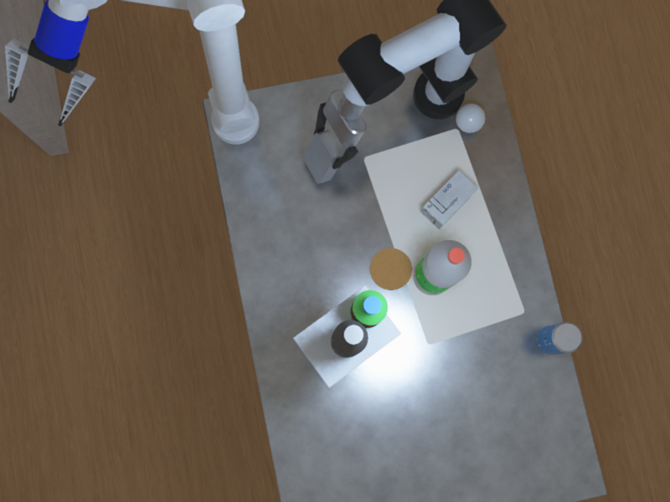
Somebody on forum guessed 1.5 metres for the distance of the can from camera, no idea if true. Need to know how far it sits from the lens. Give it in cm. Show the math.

True span ≈ 6.5 cm
Edge pixels: (557, 322), (561, 353)
Span in the image = √((561 - 557)² + (353 - 322)²) = 31 px
Focal length ≈ 820 px
Distance = focal length · true span / span in the image = 820 · 6.5 / 31 = 171.9 cm
